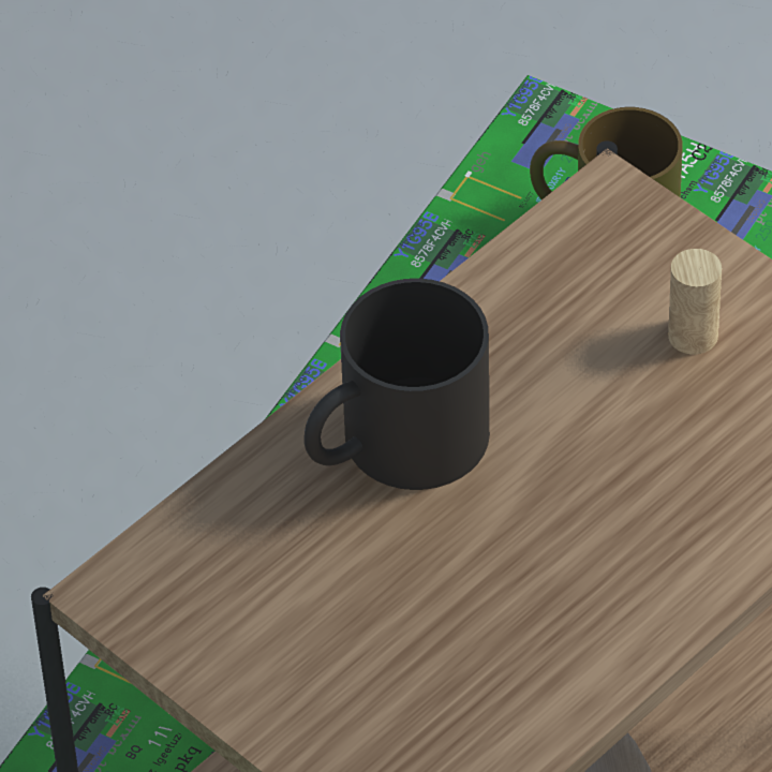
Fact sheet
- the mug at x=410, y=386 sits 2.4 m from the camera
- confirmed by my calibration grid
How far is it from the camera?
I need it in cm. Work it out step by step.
Depth ≈ 240.0 cm (your figure)
So the depth is 240.0 cm.
